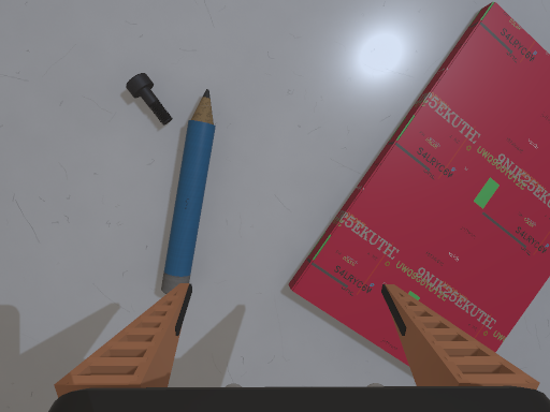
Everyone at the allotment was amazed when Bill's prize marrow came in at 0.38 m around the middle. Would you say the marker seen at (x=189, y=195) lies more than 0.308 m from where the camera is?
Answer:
No
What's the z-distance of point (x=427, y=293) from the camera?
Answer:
0.258 m
